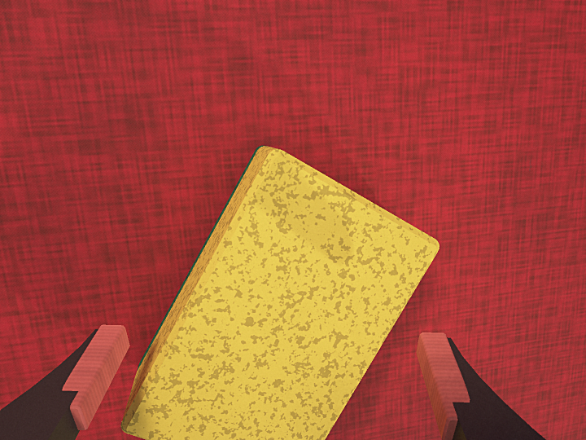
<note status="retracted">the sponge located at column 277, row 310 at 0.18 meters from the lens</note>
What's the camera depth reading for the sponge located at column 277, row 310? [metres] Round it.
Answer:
0.13 meters
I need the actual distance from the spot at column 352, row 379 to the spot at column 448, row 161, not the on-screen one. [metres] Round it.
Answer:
0.09 meters
